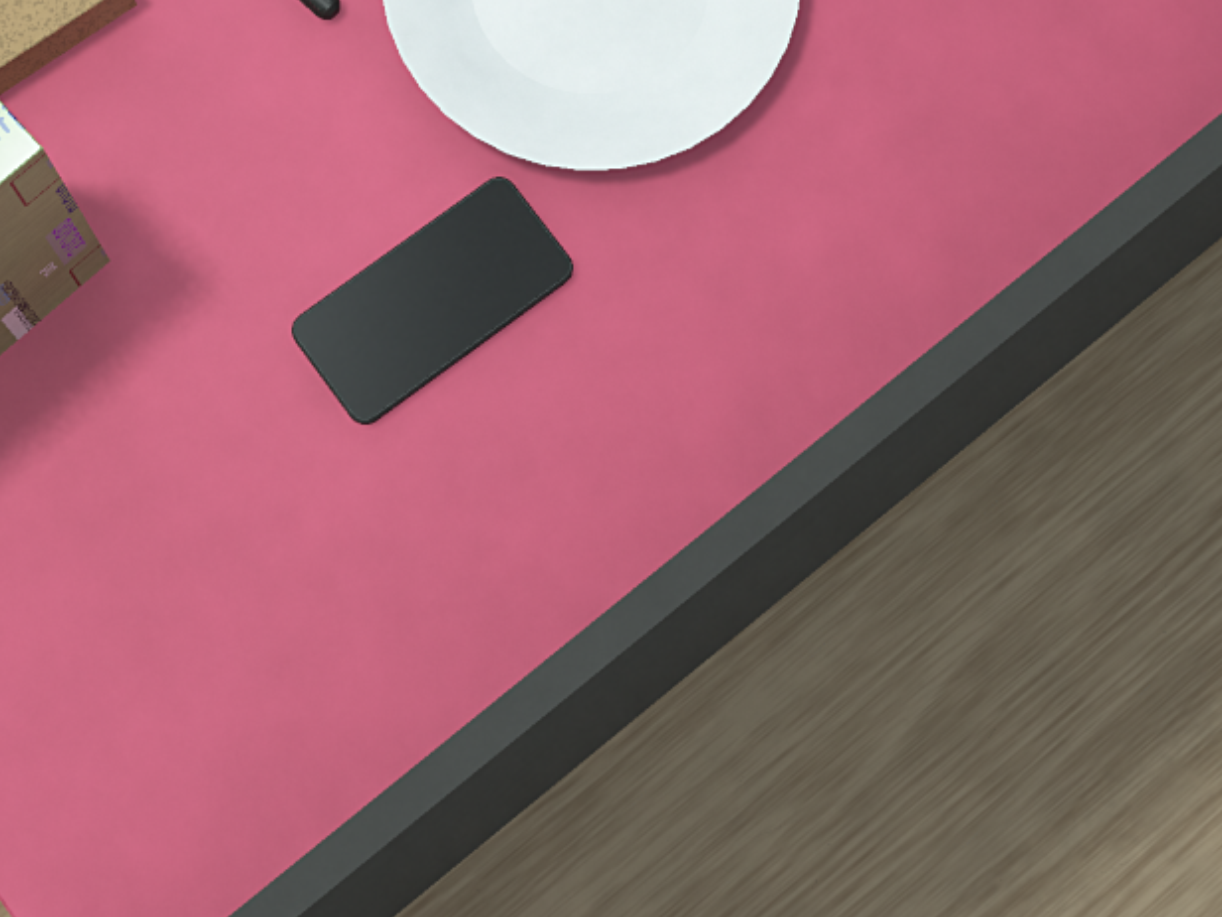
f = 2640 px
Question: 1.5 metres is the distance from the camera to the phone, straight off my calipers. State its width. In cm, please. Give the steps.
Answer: Depth = 150.0 cm, as given
Opposite edges: (395, 248), (471, 352)
Size in pixels = √((471 − 395)² + (352 − 248)²) = 129 px
True size = depth × size in pixels ÷ focal length = 150.0 × 129 ÷ 2640 = 7.3 cm
